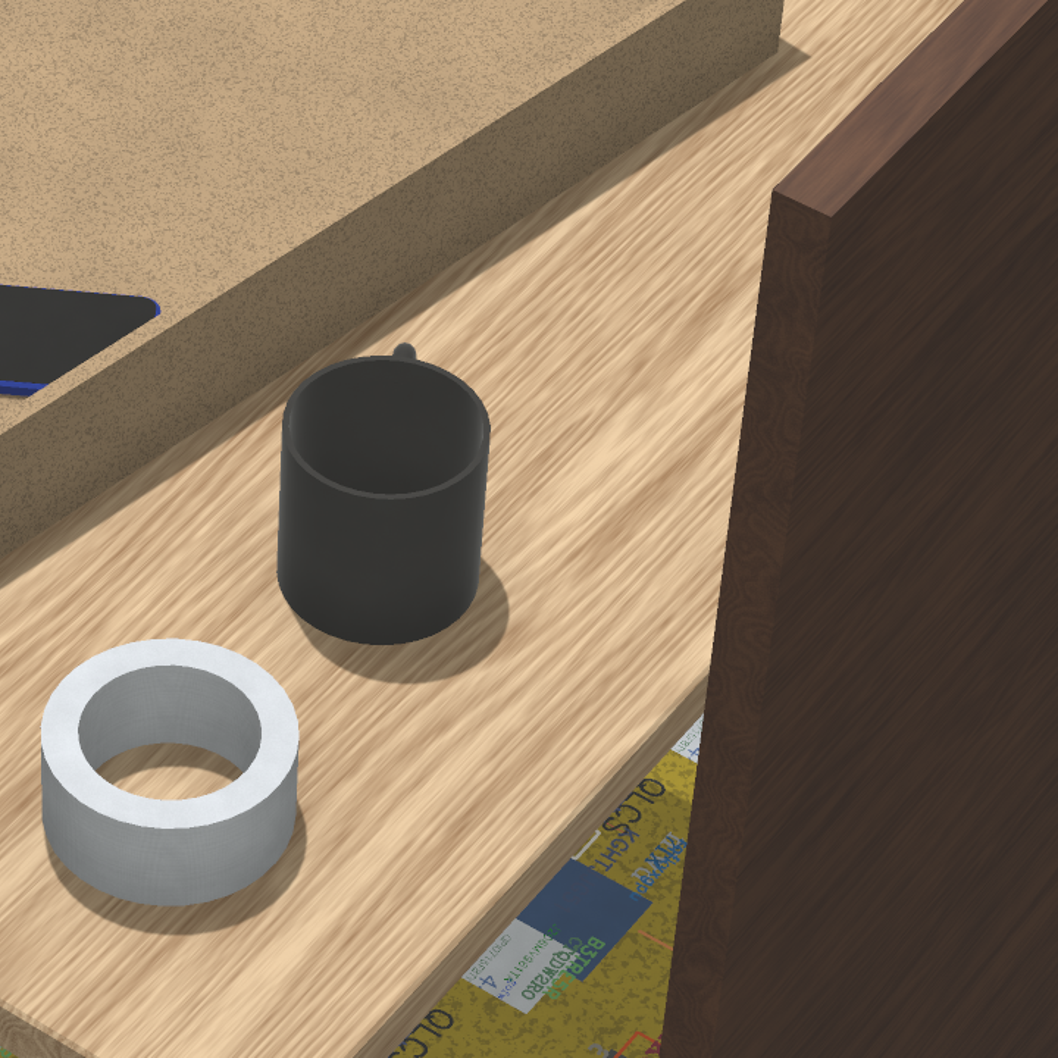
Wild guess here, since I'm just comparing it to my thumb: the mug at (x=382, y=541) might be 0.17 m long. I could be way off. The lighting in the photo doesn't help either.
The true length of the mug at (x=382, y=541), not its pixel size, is 0.13 m.
